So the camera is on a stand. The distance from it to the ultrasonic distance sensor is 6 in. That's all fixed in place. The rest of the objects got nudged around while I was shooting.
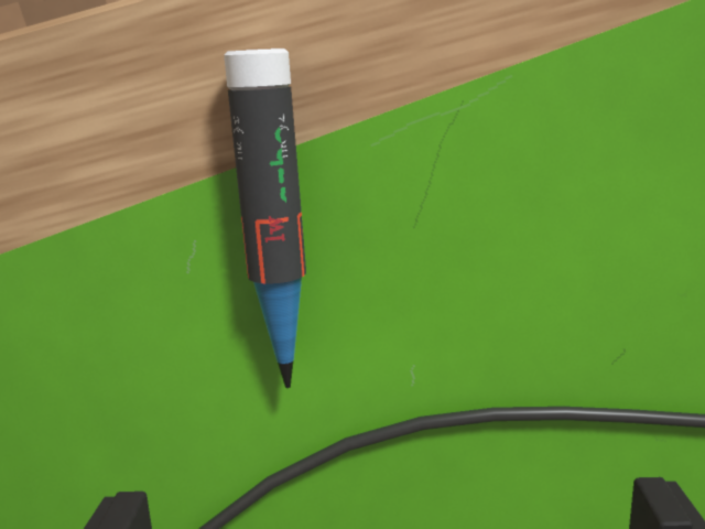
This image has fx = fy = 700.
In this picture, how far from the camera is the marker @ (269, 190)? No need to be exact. 8 in.
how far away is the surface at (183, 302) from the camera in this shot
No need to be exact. 9 in.
